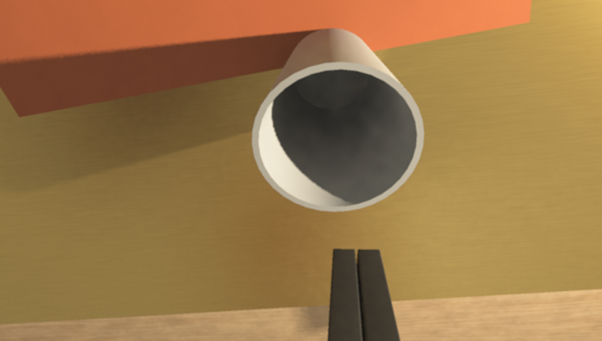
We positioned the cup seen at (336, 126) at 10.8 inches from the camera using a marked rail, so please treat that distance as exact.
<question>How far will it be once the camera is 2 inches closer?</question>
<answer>8.8 inches</answer>
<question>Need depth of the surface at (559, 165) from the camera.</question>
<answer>Approx. 12.5 inches</answer>
